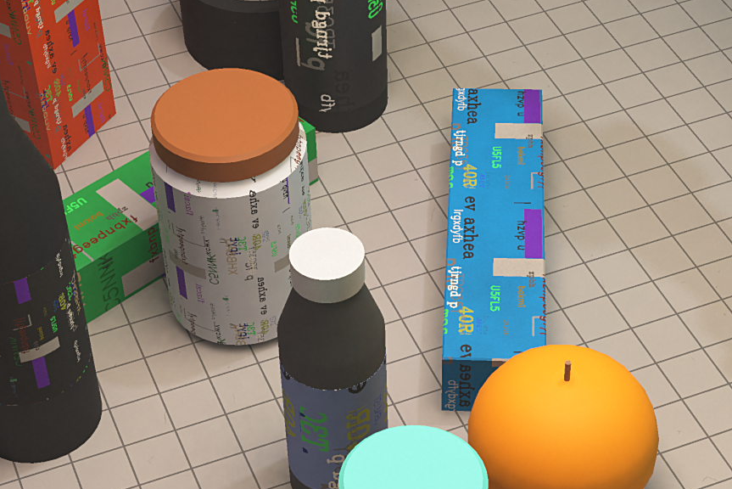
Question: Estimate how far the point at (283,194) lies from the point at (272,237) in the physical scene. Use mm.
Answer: 23 millimeters

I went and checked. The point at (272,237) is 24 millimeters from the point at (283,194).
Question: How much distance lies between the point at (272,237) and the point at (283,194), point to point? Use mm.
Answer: 24 millimeters

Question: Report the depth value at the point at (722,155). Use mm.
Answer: 1012 millimeters

